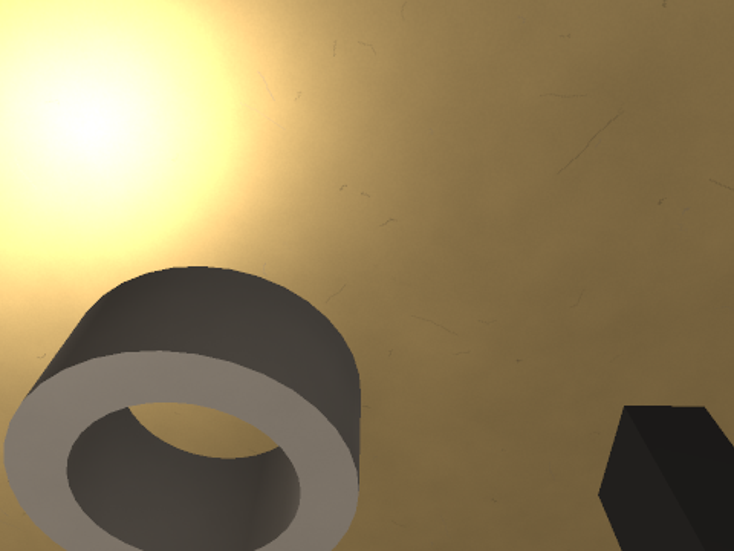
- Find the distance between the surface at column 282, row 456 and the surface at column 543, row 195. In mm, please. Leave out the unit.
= 147
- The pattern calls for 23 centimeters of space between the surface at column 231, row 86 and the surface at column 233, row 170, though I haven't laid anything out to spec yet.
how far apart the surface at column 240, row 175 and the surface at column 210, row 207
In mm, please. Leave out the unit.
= 16
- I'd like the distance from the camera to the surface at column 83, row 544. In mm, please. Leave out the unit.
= 216
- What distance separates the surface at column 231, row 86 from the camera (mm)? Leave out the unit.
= 182
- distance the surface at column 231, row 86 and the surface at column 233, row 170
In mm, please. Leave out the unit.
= 27
